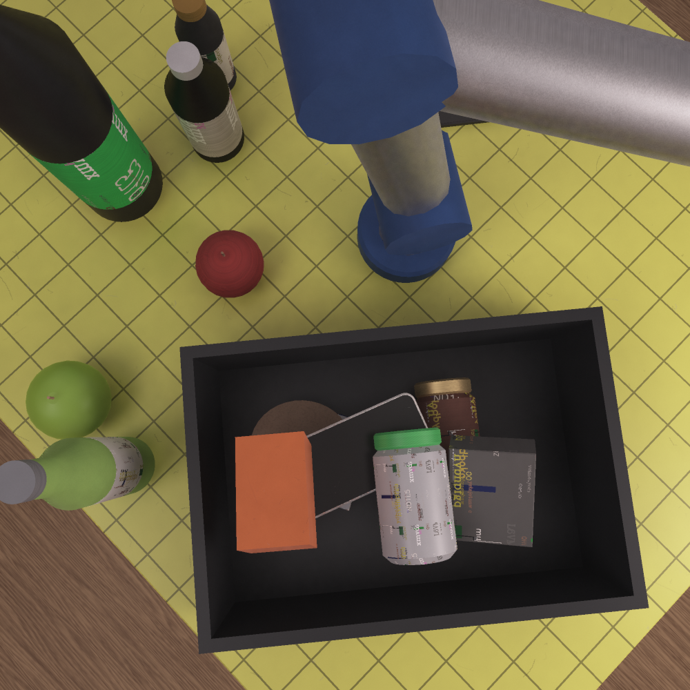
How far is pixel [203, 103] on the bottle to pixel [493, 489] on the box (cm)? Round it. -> 44
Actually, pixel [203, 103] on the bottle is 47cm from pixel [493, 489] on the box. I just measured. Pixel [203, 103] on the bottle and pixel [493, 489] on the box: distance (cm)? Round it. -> 47
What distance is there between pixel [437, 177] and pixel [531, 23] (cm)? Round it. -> 19
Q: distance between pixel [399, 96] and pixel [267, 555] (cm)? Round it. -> 53
